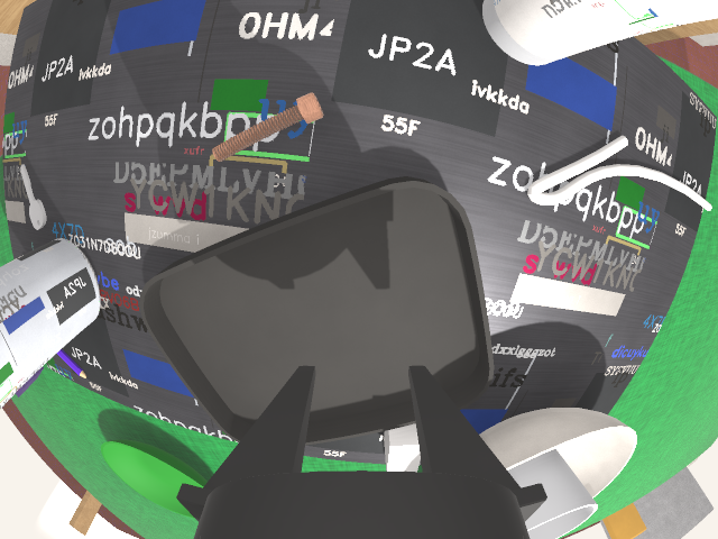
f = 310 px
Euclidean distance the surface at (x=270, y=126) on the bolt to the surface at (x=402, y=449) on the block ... 18.5 cm
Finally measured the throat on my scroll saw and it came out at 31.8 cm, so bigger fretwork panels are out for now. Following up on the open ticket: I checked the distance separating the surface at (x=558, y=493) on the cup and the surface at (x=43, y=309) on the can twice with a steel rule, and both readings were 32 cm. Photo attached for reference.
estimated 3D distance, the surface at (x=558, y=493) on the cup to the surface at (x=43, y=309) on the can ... 32 cm
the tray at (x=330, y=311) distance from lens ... 16 cm
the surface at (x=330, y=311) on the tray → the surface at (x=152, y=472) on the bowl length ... 32 cm
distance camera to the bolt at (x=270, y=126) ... 11.9 cm
